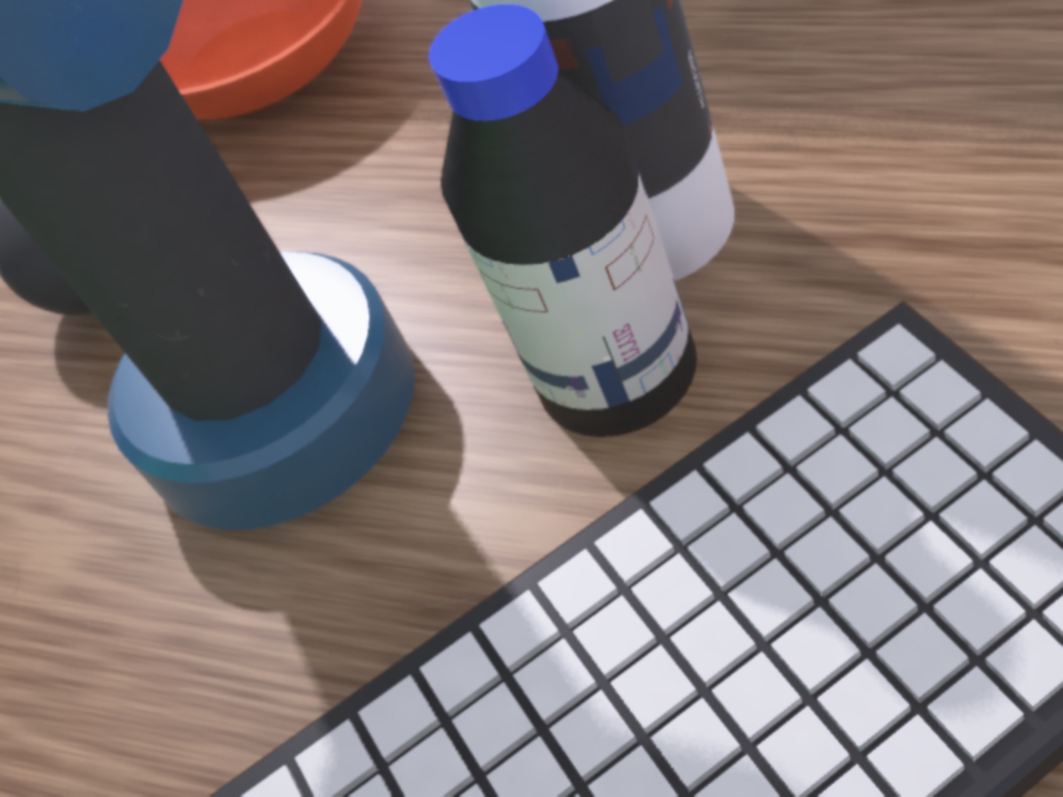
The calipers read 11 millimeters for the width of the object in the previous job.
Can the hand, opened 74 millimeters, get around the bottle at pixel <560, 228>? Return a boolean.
True
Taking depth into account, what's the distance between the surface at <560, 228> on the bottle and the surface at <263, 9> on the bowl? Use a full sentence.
The straight-line distance between the surface at <560, 228> on the bottle and the surface at <263, 9> on the bowl is 321 millimeters.
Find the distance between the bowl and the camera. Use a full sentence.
Seen from the camera, the bowl lies at a depth of 623 millimeters.
